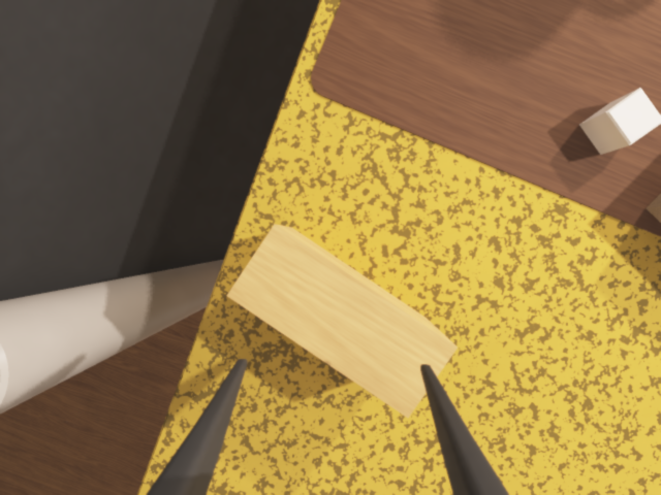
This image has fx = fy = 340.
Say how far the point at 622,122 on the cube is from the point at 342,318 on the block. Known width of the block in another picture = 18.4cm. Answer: 22.6cm
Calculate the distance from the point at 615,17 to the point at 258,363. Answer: 37.2cm
